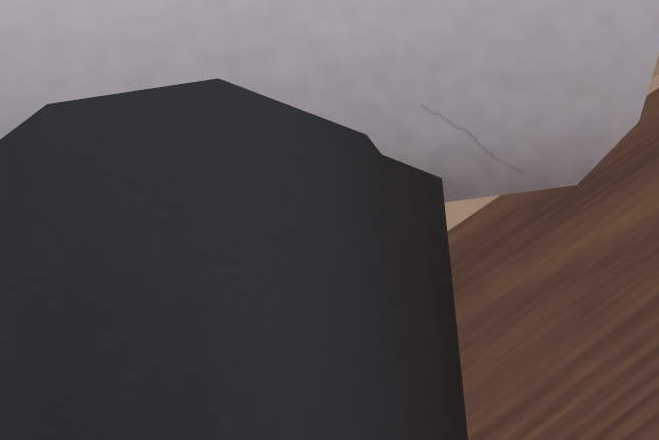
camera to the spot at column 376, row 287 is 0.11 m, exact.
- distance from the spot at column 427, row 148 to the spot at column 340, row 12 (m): 0.018
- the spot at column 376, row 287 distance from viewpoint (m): 0.11
